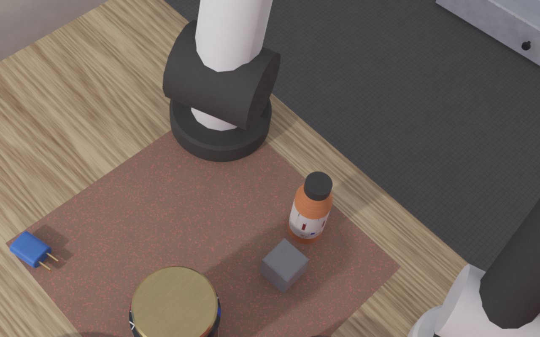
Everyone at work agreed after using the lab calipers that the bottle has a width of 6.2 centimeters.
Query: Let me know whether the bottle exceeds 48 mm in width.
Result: Yes.
